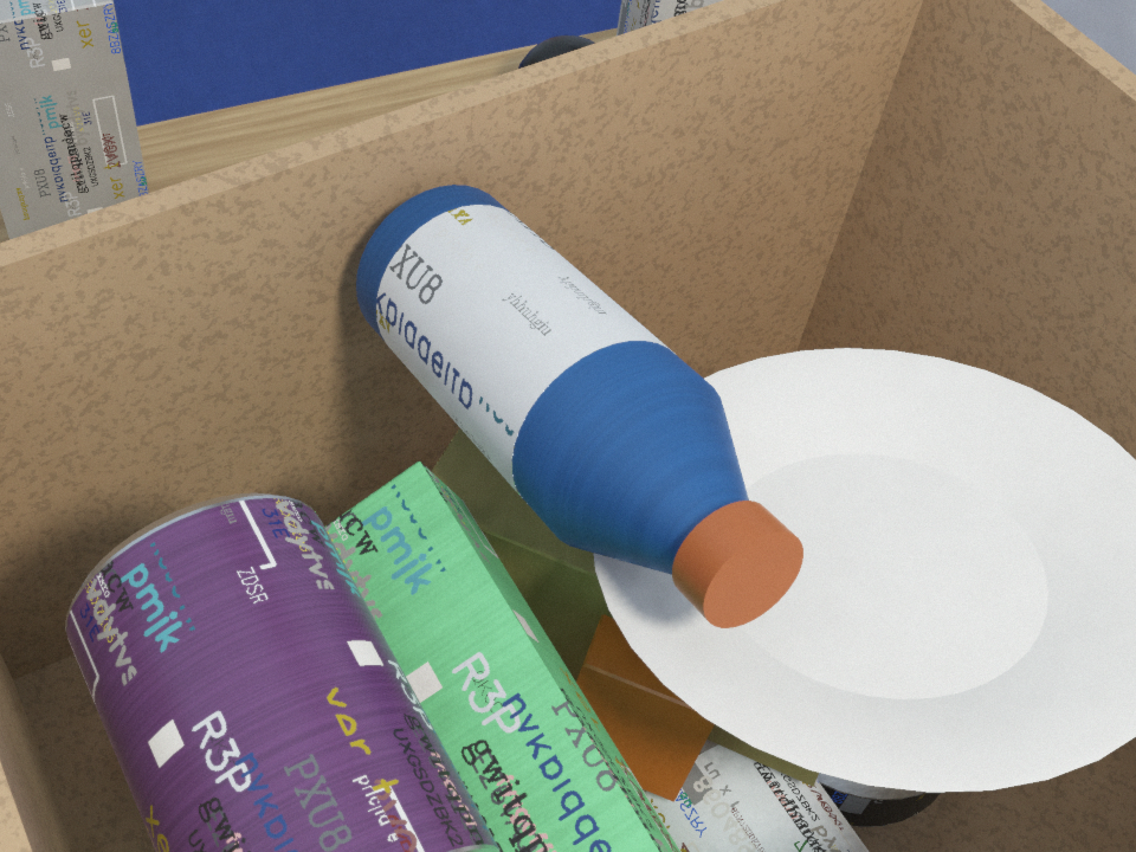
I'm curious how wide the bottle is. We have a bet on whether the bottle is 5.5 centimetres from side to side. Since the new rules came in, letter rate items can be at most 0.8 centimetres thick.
about 5.6 centimetres
